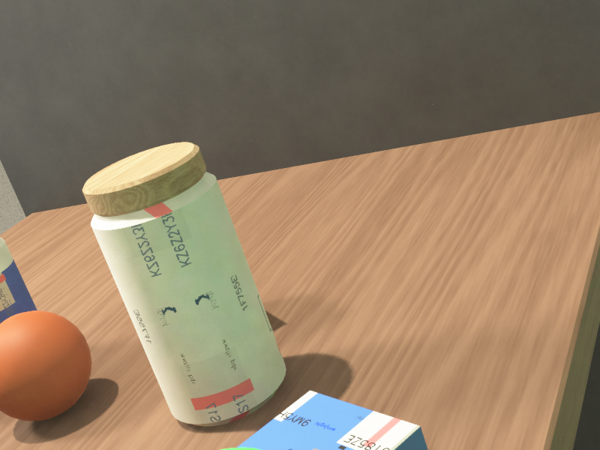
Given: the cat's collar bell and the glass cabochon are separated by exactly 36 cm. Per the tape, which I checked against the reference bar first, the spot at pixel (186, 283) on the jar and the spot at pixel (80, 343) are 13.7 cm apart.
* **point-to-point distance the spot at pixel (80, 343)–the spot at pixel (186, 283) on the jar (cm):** 13.7
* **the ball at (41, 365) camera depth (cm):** 55.1
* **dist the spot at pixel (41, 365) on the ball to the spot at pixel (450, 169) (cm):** 40
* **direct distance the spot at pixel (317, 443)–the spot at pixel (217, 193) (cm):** 15.2
